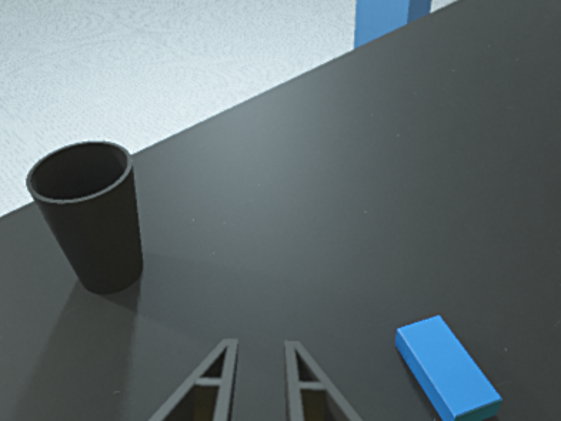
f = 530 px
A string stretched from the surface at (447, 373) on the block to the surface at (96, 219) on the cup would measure 9.6 inches.
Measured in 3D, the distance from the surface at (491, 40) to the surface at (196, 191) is 19.5 inches.
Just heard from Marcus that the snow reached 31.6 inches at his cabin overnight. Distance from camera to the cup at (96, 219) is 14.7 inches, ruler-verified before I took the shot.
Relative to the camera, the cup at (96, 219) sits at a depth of 14.7 inches.
